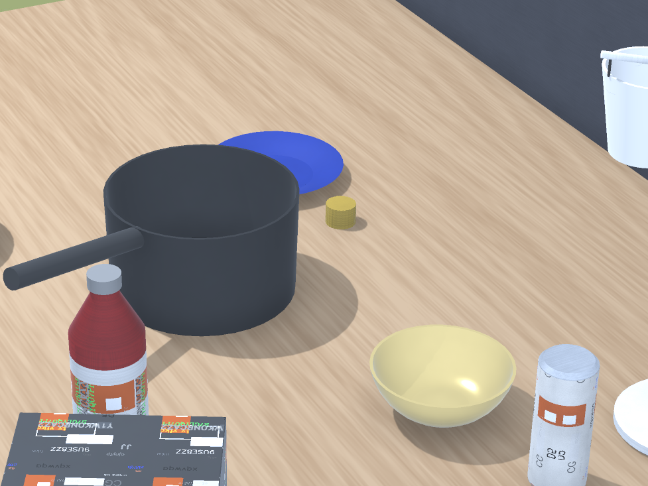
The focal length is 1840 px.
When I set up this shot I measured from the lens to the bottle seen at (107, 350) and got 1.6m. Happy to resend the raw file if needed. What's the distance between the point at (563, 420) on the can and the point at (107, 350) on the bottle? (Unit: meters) 0.4m.
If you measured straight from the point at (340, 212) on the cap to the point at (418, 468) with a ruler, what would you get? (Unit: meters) 0.44m.
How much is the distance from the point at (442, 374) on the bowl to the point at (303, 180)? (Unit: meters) 0.43m.
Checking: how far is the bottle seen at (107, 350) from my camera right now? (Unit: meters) 1.6m.
